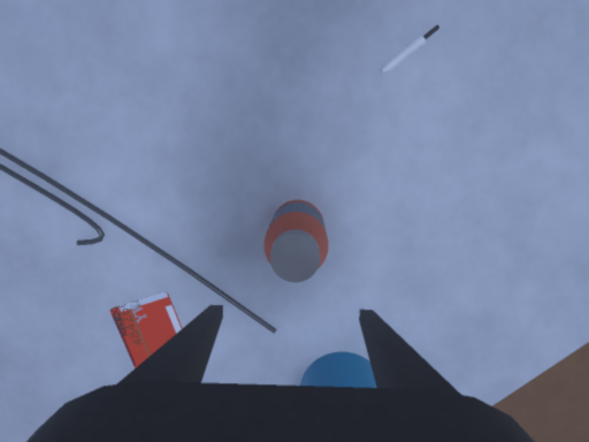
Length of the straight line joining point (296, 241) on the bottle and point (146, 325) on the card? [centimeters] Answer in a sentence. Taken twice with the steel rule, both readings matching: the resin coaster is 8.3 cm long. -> It's about 19.1 cm.
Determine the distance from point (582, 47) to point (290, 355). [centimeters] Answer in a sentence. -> The distance is about 33.4 cm.
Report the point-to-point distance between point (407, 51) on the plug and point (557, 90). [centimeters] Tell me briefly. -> 12 cm or so.
